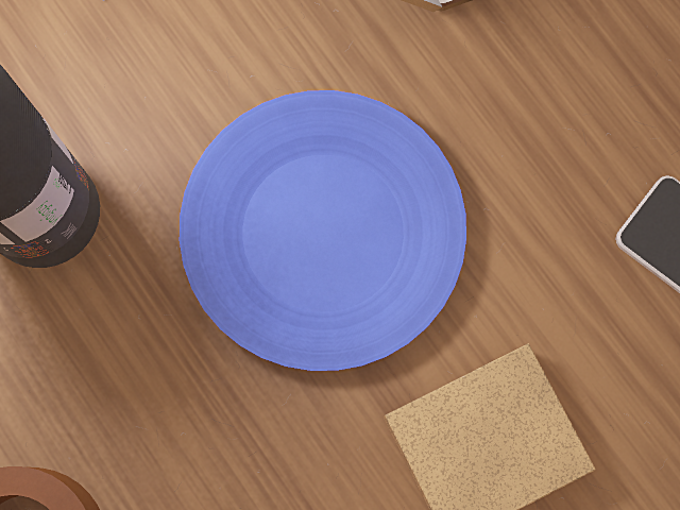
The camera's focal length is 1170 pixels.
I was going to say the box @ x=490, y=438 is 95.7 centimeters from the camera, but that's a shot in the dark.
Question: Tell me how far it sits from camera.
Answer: 82.1 centimeters

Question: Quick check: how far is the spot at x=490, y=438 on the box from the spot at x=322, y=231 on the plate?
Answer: 19.7 centimeters

